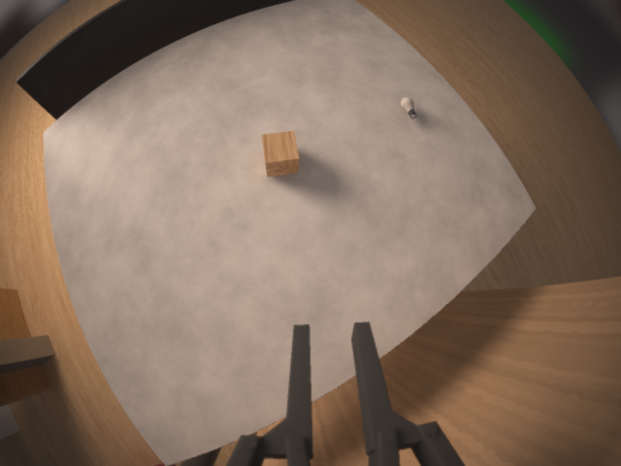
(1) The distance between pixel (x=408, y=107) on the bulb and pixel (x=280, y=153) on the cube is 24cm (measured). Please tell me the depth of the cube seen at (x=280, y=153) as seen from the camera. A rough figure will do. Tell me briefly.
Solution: 32cm.
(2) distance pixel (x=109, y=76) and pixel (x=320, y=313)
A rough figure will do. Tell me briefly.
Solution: I get 73cm.
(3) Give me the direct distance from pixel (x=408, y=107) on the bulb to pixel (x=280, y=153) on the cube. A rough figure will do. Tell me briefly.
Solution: I get 24cm.
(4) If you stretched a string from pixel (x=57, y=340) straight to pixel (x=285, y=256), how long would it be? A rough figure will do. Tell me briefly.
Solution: Straight line: 148cm.
